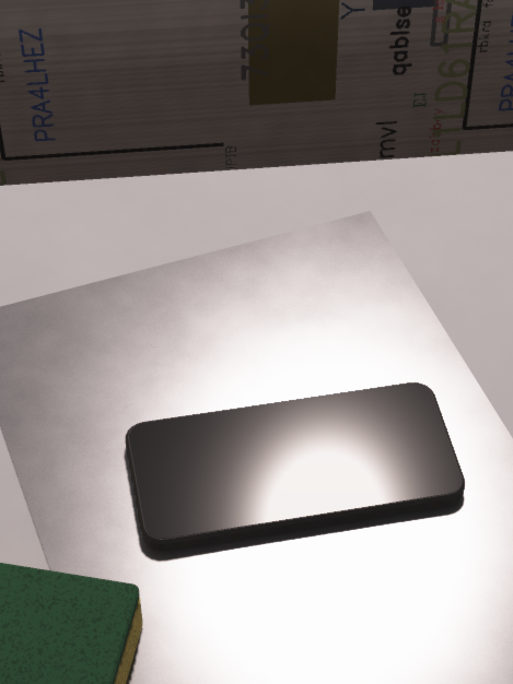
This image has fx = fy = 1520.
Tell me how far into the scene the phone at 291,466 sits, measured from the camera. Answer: 70.4 centimeters
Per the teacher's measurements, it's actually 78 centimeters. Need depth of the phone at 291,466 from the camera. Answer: 78 centimeters
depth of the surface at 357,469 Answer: 77.8 centimeters
